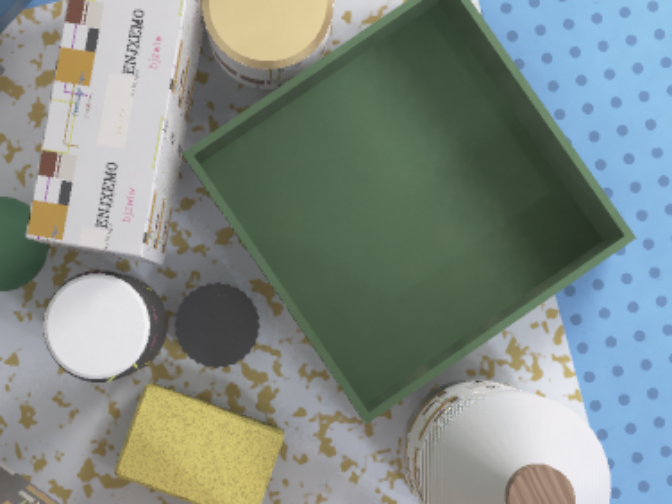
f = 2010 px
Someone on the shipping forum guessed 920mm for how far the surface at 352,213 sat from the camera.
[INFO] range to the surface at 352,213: 1221mm.
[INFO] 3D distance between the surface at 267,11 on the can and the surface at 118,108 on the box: 130mm.
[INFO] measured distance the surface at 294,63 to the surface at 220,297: 161mm.
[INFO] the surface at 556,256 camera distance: 1224mm.
